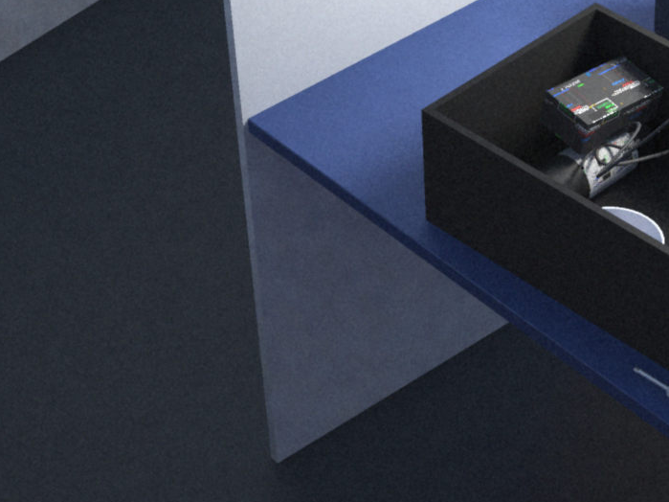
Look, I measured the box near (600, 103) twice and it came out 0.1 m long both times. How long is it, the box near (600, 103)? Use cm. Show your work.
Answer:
True span = 10.0 cm, as given
There's nothing to calculate: the length is 10.0 cm.
